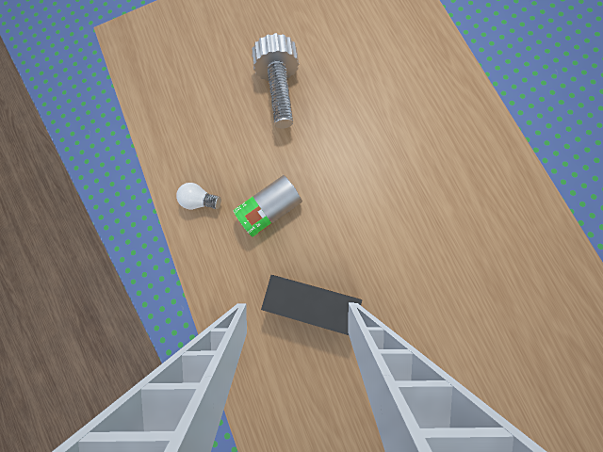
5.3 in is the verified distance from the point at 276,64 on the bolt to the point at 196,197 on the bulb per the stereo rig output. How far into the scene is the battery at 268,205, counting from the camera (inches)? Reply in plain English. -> 10.3 in.
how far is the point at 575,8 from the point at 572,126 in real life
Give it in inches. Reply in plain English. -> 4.7 in
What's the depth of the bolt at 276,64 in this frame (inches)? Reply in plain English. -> 11.2 in from the camera.
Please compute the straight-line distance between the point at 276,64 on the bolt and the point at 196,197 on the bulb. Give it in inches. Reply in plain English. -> Based on your figure, 5.3 in.
